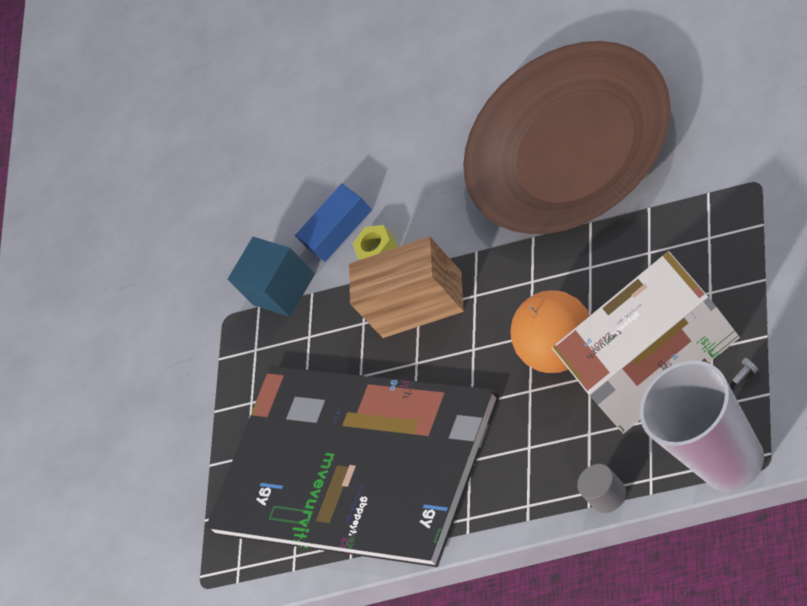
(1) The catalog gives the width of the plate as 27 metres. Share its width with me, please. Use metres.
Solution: It looks closer to 0.19 metres, so I'd double-check that 27 metres.
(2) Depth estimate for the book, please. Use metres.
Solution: Depth: 2.42 metres.
